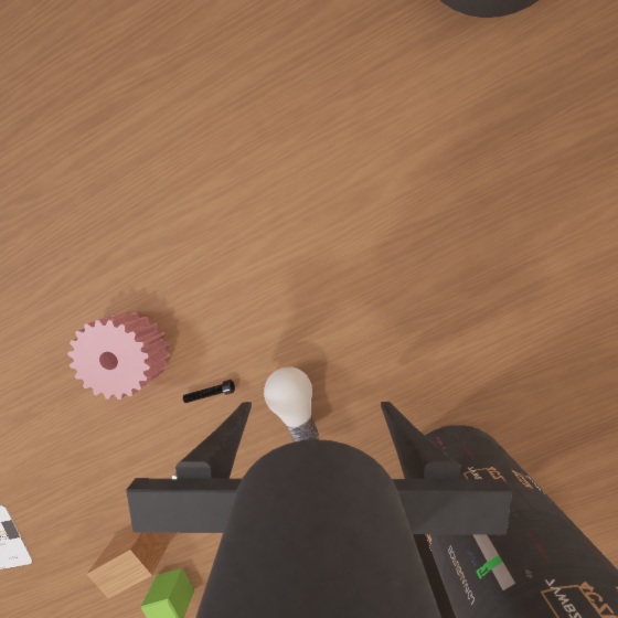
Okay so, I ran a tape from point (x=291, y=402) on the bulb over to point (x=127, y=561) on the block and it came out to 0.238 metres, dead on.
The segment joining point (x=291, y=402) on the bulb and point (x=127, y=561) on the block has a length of 0.238 metres.
